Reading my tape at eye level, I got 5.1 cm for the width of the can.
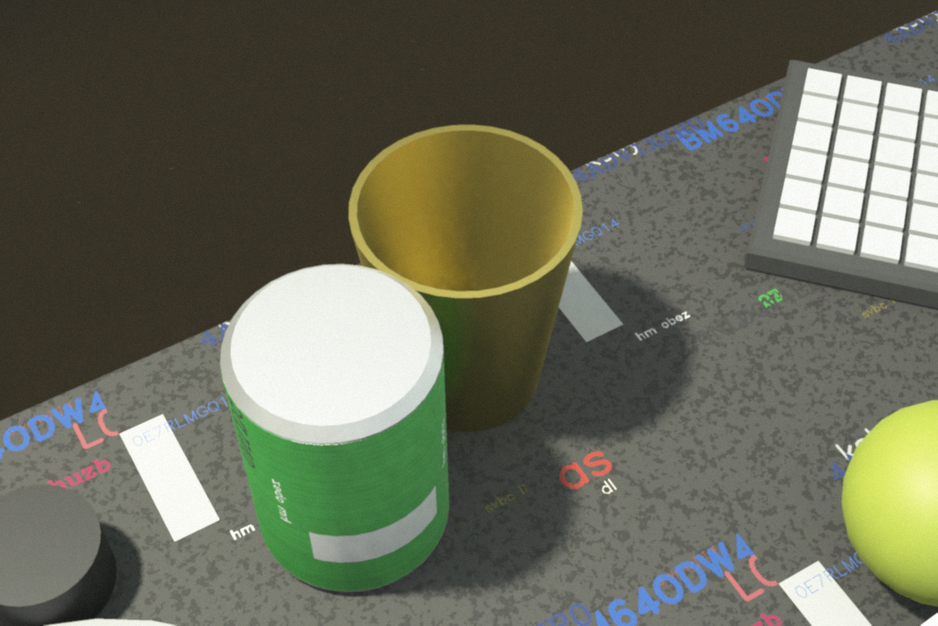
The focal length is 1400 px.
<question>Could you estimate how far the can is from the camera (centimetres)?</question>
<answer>31.8 cm</answer>
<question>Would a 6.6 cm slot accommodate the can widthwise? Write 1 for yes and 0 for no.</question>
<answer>1</answer>
